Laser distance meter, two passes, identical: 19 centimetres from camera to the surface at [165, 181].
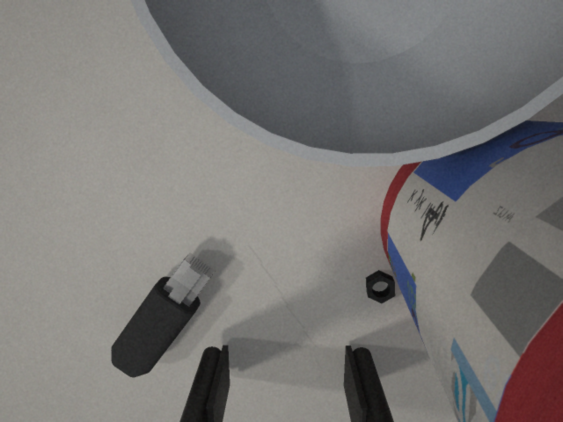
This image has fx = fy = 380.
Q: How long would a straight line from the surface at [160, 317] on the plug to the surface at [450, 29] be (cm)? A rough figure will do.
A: Approx. 18 centimetres
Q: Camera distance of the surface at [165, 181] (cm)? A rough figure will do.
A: 19 centimetres
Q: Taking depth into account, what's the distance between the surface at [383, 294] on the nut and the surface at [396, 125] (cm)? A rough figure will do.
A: Approx. 9 centimetres
